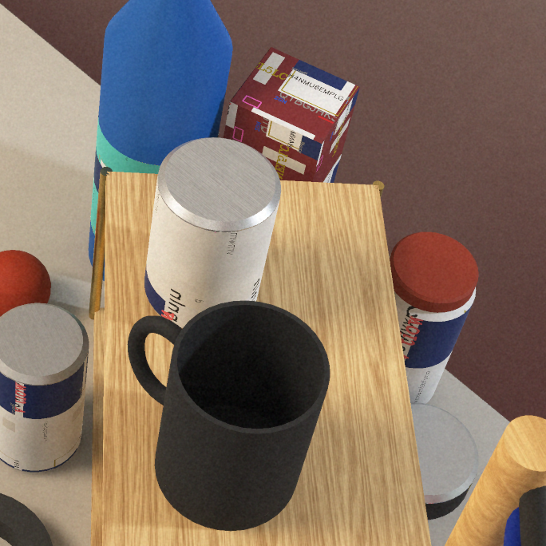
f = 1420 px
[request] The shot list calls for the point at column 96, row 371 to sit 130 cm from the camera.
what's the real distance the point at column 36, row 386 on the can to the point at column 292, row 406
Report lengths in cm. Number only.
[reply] 18.8
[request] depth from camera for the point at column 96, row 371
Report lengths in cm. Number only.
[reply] 106.6
